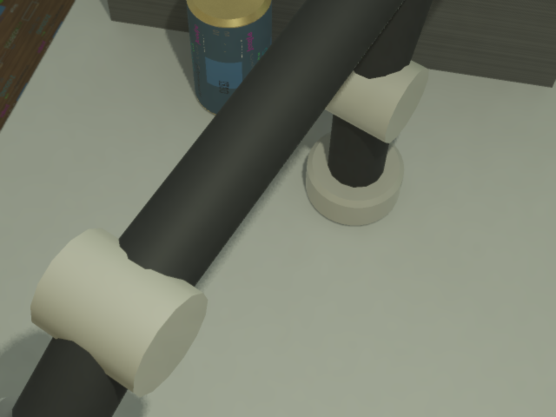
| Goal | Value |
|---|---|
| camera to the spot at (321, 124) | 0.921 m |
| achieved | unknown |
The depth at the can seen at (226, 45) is 0.728 m.
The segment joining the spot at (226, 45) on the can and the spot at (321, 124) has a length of 0.124 m.
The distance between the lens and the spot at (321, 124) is 0.81 m.
